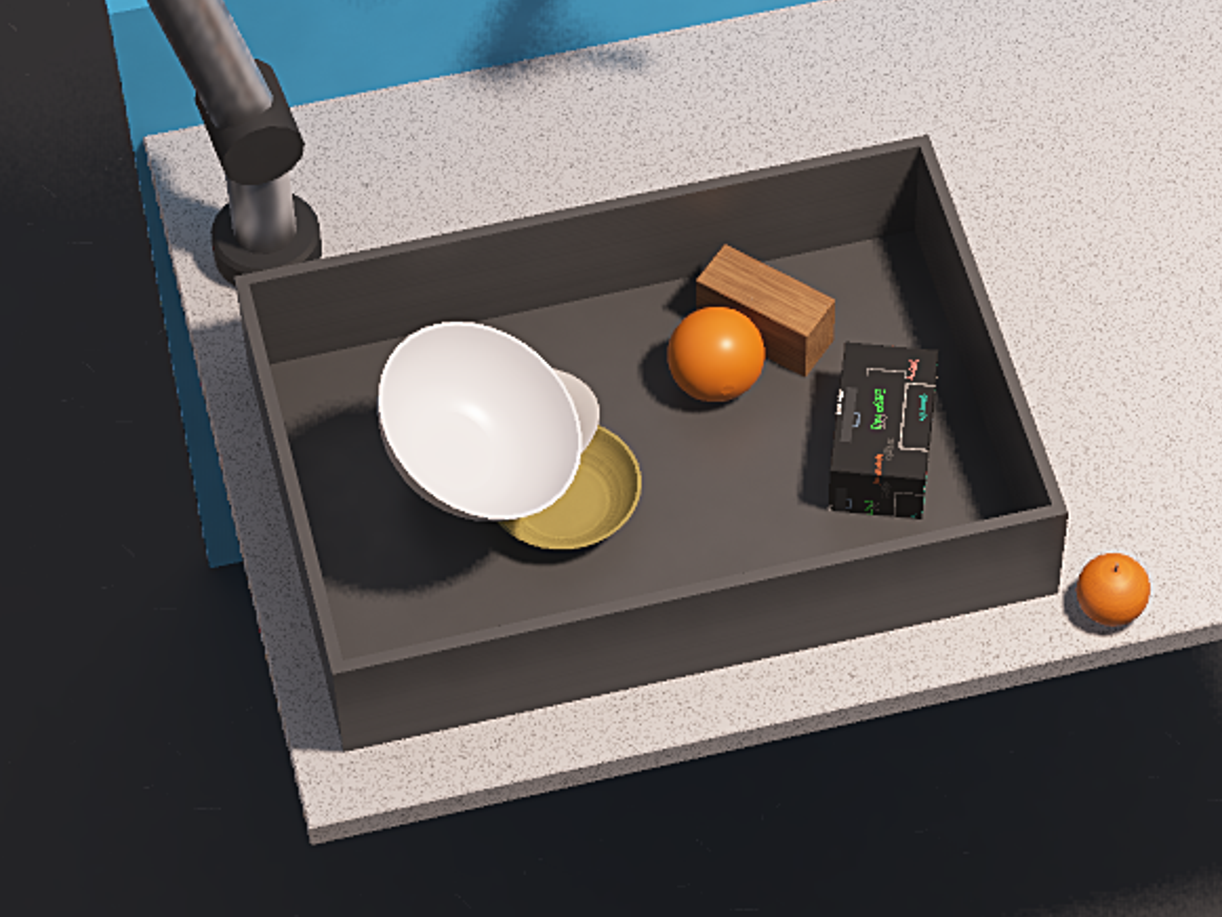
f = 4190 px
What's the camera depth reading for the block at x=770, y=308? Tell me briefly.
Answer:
The camera is 3.53 m from the block at x=770, y=308.
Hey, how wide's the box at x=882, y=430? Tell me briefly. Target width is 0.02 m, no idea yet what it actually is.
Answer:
0.08 m wide.
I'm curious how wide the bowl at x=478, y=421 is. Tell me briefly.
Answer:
Close to 0.16 m.
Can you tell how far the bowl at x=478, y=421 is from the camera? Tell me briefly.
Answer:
That's 3.43 m.
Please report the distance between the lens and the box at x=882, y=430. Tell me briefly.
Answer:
Its depth is about 3.46 m.
